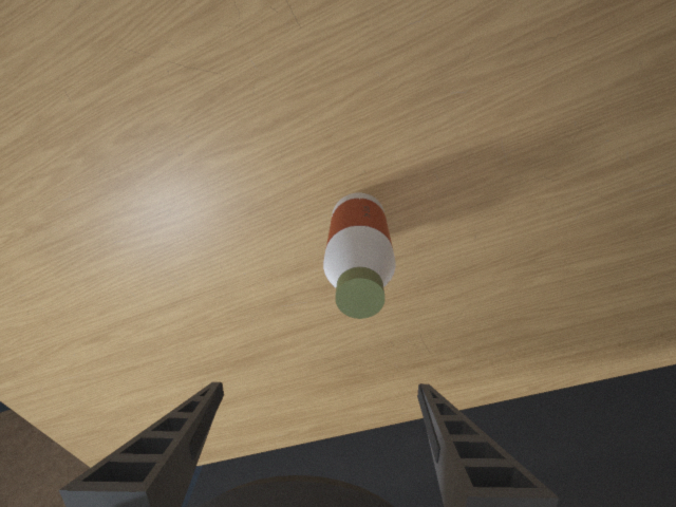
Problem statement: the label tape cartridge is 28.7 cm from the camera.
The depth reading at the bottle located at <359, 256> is 20.1 cm.
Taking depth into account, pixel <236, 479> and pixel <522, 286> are 73.3 cm apart.
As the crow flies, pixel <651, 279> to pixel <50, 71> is 57.9 cm.
